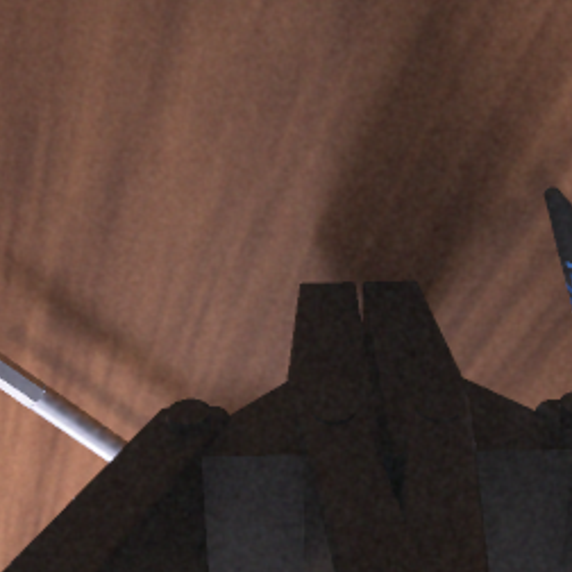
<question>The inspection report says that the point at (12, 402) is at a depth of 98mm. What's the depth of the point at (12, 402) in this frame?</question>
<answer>98mm</answer>
